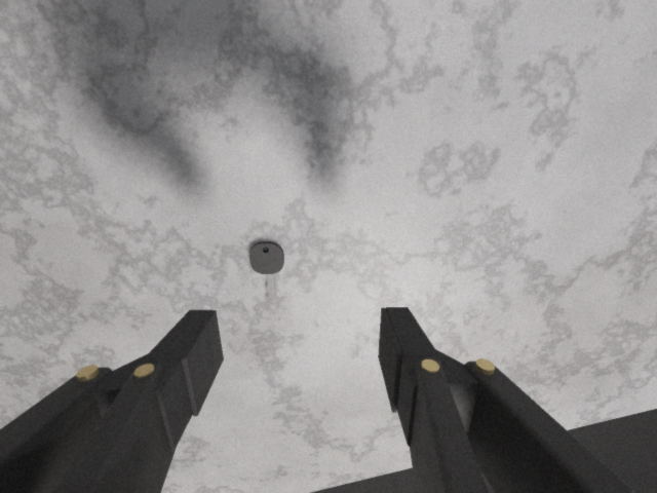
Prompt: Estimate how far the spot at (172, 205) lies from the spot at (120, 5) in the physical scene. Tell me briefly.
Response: Straight line: 3.7 in.

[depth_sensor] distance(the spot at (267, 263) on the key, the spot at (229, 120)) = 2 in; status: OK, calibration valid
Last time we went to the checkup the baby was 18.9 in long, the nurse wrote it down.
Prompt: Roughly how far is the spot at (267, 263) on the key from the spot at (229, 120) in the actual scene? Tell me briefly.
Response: Straight line: 2 in.

